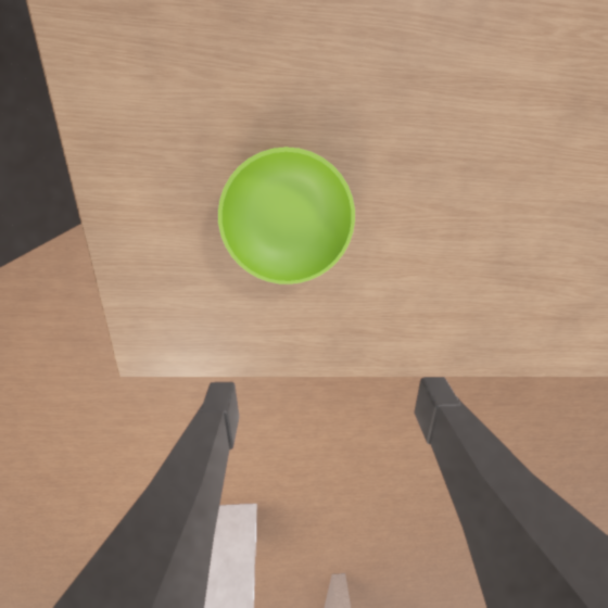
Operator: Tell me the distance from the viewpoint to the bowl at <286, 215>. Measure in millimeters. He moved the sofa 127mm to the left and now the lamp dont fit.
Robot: 299mm.
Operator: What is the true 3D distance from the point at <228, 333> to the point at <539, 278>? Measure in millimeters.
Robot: 341mm
